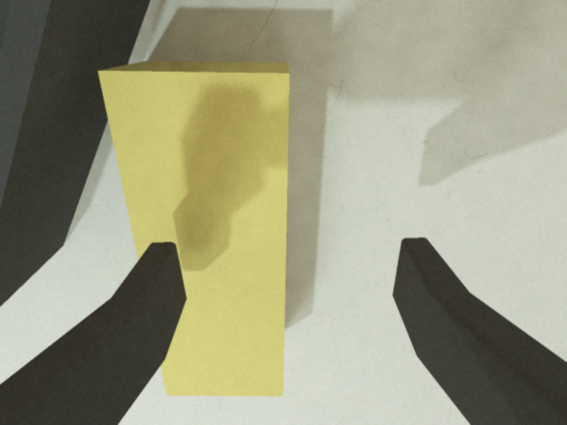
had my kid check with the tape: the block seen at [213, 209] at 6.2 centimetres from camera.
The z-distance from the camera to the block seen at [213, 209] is 6.2 centimetres.
